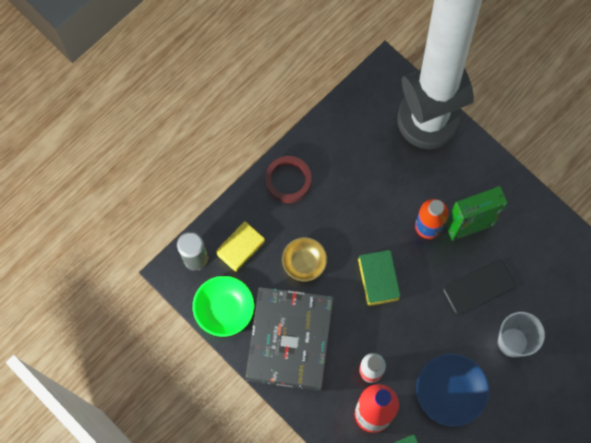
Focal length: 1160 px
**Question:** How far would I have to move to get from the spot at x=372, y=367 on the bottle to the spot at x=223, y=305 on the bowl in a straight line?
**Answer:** Around 36 cm.

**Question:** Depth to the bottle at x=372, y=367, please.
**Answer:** Around 233 cm.

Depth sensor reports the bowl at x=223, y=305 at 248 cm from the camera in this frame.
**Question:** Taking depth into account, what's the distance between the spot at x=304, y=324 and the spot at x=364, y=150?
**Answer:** Around 42 cm.

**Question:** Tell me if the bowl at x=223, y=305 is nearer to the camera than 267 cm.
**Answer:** Yes.

